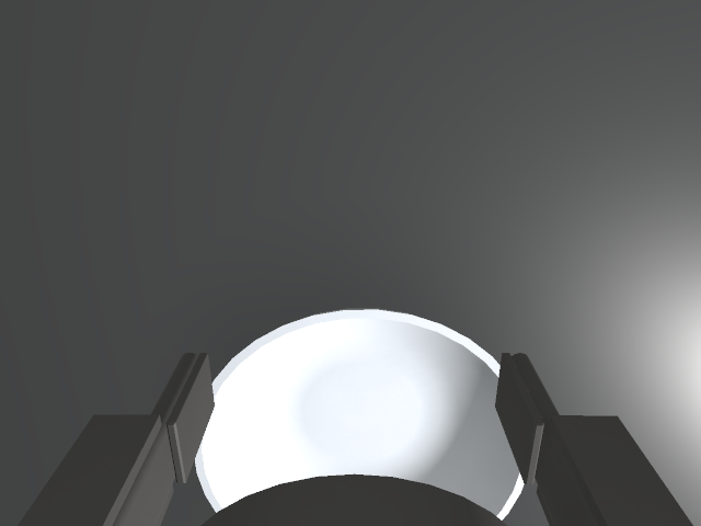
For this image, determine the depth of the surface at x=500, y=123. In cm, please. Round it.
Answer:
roughly 17cm
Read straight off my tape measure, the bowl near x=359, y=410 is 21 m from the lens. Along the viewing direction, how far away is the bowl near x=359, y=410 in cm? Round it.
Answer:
That 21 m doesn't fit this picture. I'd estimate 21cm.
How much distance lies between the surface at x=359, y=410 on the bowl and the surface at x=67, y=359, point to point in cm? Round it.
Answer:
roughly 12cm
